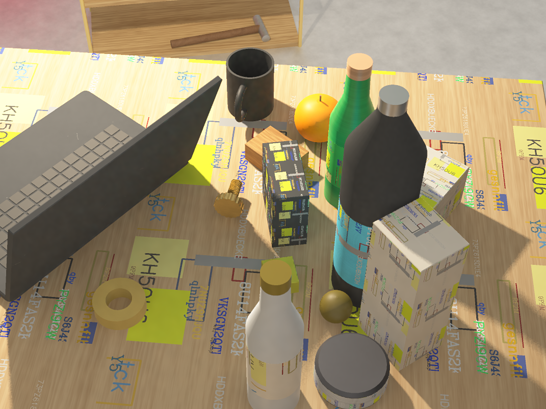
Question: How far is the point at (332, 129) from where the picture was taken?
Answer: 110.6 cm.

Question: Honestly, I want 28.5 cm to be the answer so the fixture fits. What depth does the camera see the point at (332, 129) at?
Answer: 110.6 cm.

